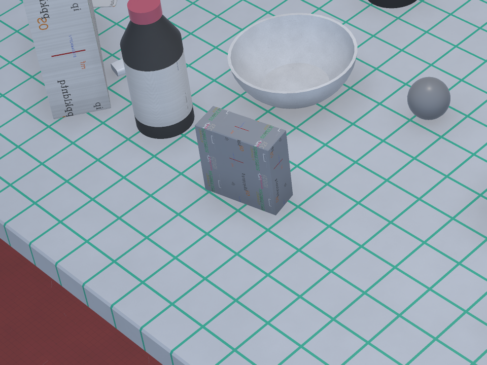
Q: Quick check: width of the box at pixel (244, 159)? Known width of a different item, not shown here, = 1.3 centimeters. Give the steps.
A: Depth ≈ 118.8 cm
Endpoints: (198, 144), (290, 176)
Size in pixels = √((290 - 198)² + (176 - 144)²) = 97 px
Focal length ≈ 1360 px
True size = depth · size in pixels / focal length = 118.8 · 97 / 1360 = 8.5 cm
